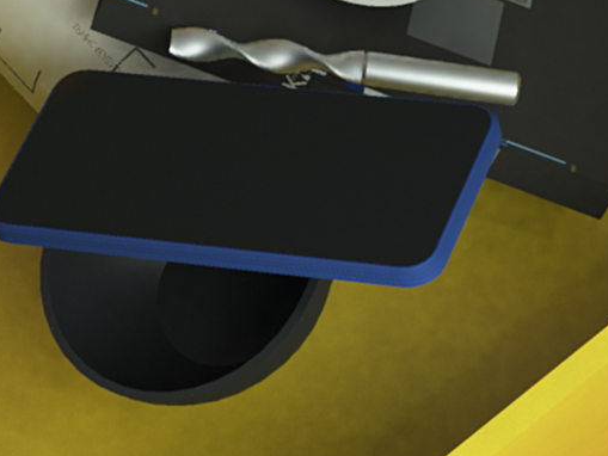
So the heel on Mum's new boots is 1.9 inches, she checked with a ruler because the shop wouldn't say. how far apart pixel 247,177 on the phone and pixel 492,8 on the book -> approx. 5.6 inches
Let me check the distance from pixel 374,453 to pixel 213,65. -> approx. 5.3 inches
